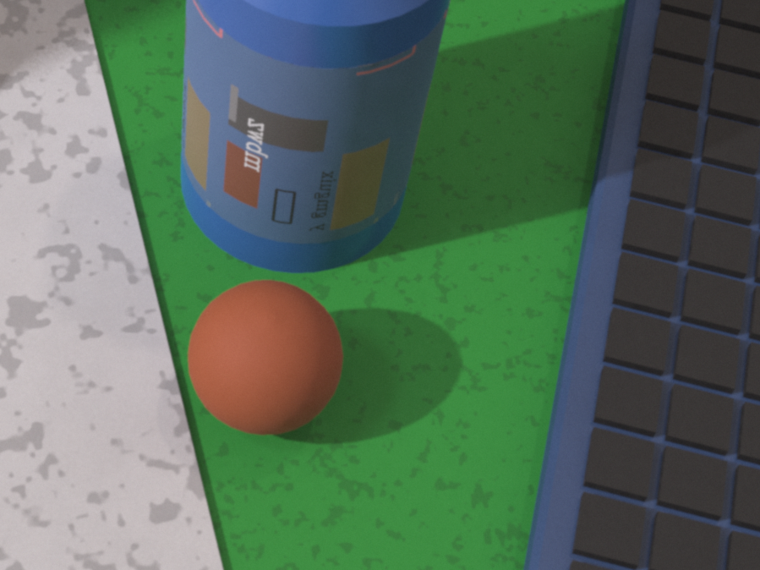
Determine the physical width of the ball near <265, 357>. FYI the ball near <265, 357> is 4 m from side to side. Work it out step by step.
4 m can't be right, so I'll go by the picture.
Distance from the camera ≈ 39.8 cm
Edges: (189, 346), (341, 368)
Size in pixels = sqrt((341 - 189)^2 + (368 - 346)^2) = 154 px
Focal length ≈ 1580 px
Physical size = distance from the camera * size in pixels / focal length = 39.8 * 154 / 1580 = 3.9 cm
